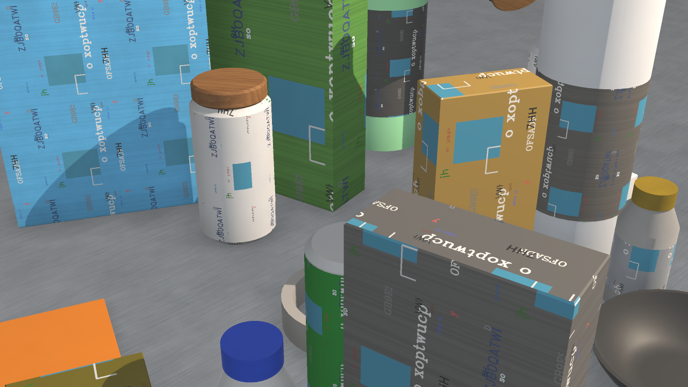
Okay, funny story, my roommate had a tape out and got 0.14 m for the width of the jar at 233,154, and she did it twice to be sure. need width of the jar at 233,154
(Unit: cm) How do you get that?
Actual size = 14.0 cm (as stated)
Answer: 14.0 cm
